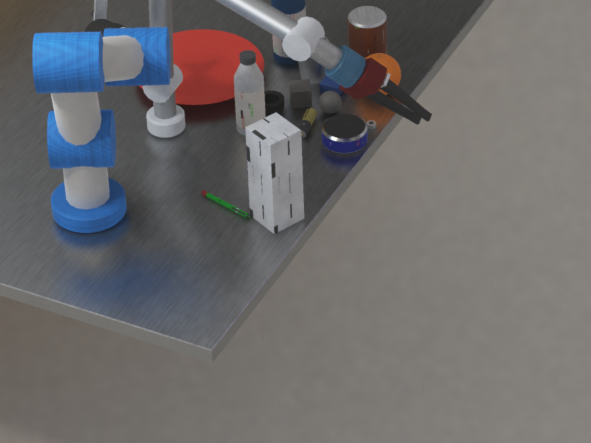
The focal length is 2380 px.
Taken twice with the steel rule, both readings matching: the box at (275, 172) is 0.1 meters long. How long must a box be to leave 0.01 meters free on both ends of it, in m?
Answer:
That comes to 0.12 meters.
